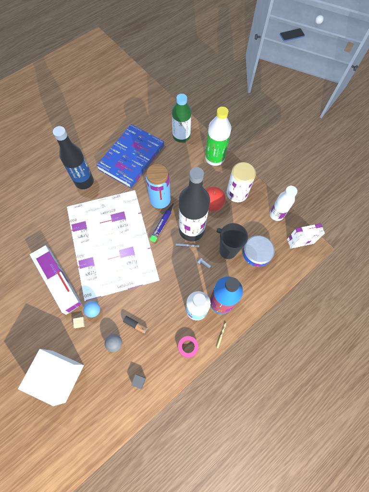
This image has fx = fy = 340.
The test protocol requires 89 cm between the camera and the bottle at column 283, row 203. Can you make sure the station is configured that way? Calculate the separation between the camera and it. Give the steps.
Real size ≈ 4.3 cm
Endpoints: (277, 198), (290, 207)
Size in pixels = √((290 − 277)² + (207 − 198)²) = 16 px
Distance from the camera = focal length × real size ÷ size in pixels = 340 × 4.3 ÷ 16 = 91.4 cm
